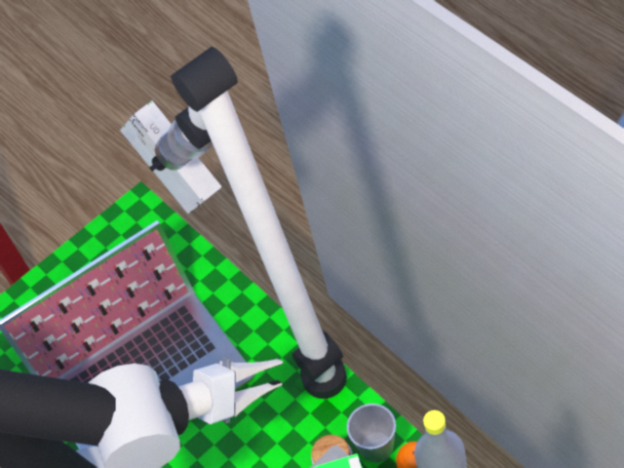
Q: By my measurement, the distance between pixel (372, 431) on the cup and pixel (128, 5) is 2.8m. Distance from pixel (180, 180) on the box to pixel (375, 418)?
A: 0.63m
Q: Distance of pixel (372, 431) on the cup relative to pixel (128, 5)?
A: 2.8m
